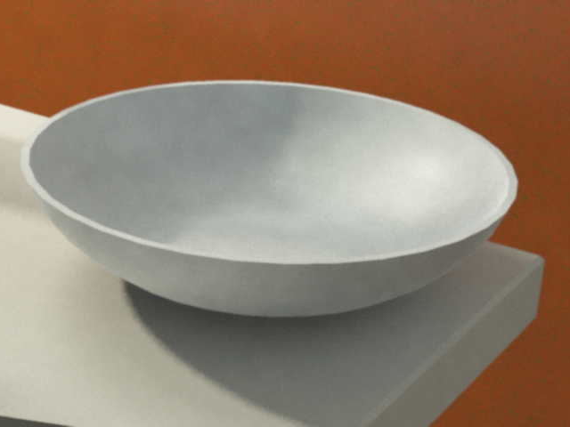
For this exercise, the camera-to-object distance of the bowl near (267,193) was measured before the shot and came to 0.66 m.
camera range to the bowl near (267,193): 0.66 m
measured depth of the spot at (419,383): 0.53 m
